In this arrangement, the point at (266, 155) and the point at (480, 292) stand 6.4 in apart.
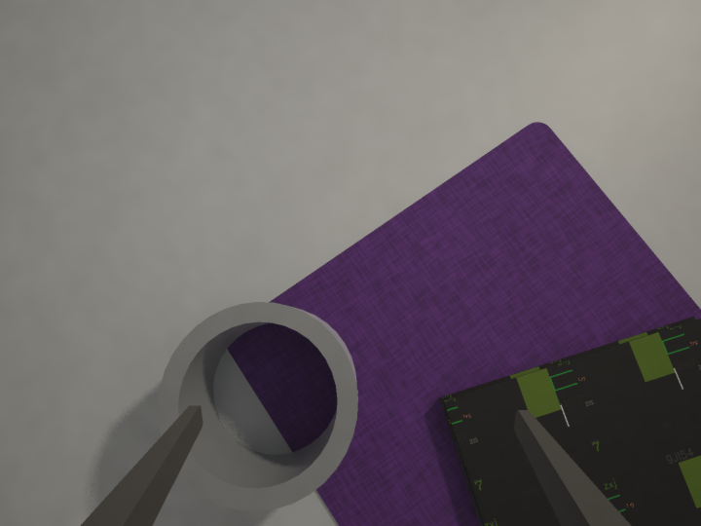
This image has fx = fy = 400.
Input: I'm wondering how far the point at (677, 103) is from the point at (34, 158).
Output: 16.8 in.
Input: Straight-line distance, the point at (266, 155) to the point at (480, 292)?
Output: 6.4 in.
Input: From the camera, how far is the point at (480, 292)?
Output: 9.6 in.
